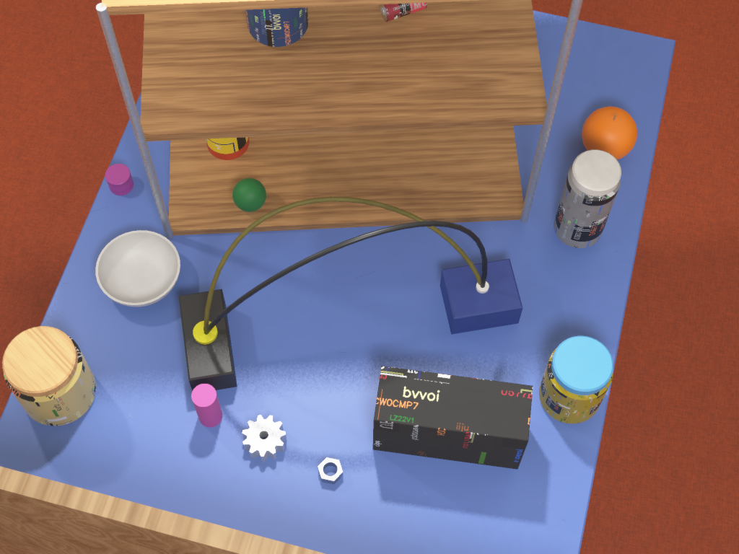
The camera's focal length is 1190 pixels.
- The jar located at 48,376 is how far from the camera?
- 1.32 metres
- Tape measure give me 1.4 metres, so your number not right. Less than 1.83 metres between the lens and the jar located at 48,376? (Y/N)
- Y
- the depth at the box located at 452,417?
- 1.38 metres
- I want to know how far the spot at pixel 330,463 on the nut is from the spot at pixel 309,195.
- 0.38 metres
